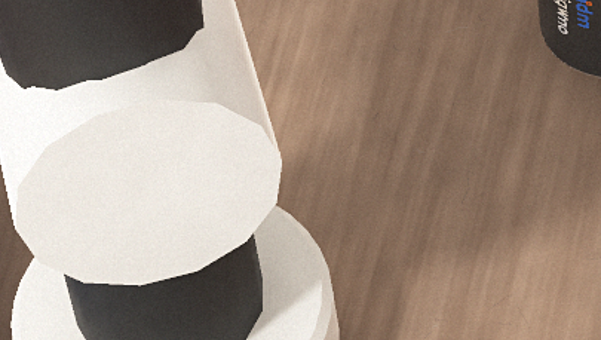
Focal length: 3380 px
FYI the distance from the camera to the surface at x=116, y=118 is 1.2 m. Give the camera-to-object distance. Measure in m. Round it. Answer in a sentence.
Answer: The answer is 1.2 m.
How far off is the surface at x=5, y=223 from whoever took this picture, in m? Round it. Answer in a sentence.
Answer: The camera is 1.4 m from the surface at x=5, y=223.
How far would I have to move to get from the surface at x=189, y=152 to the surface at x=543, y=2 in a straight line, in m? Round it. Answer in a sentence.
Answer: I get 0.3 m.
